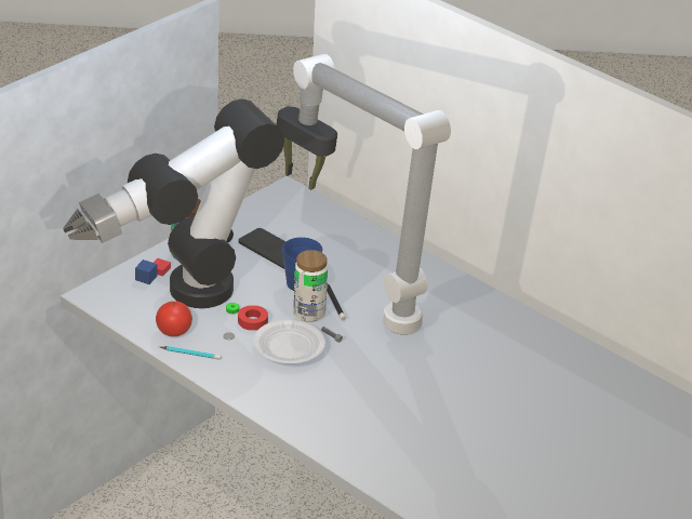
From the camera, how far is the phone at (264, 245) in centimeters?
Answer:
407 cm.
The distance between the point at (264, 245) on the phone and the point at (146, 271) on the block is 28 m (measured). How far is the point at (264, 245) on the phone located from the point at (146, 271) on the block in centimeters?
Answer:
I think there's been a mix-up: it looks like 28 cm, not 28 m.
